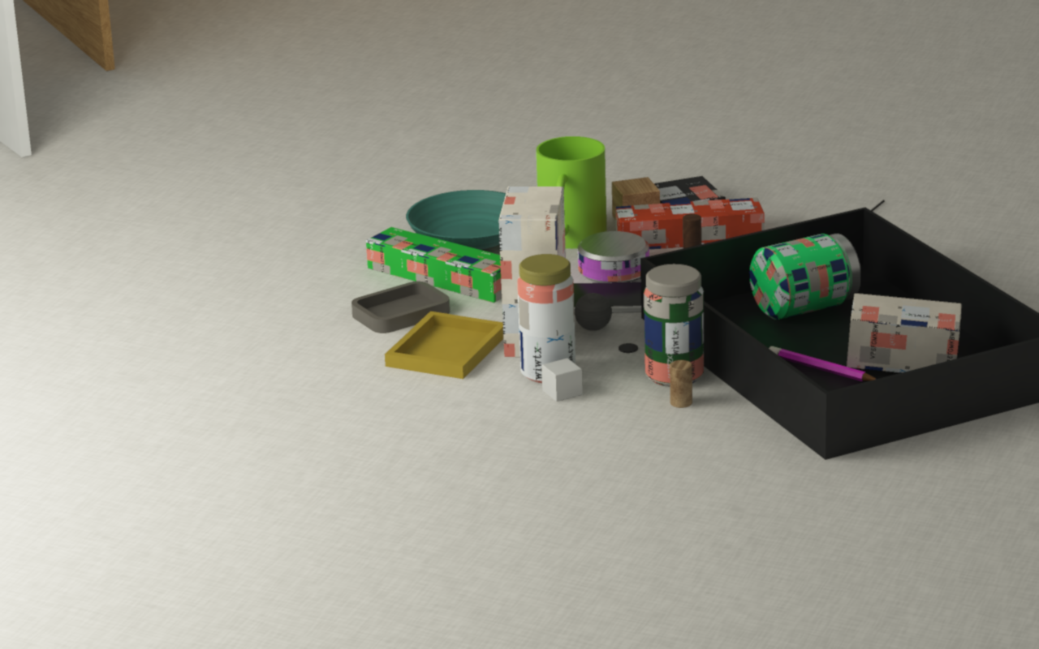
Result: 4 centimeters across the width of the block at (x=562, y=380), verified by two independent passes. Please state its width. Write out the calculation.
Physical span ≈ 4.0 cm (from the question)
There's nothing to calculate: the width is 4.0 cm.
